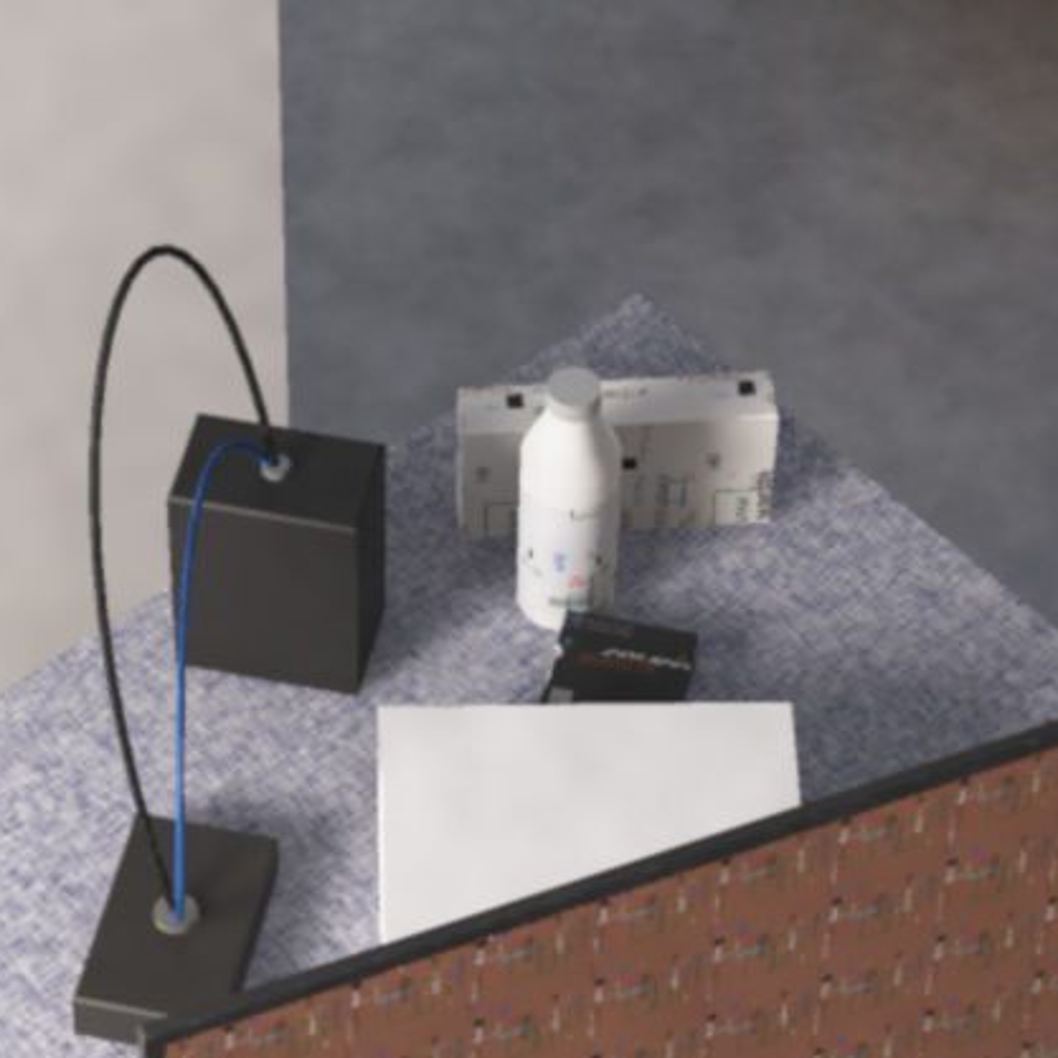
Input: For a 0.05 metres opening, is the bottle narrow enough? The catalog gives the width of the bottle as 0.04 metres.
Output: yes
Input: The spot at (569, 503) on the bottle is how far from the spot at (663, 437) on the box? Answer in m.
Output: I get 0.07 metres.
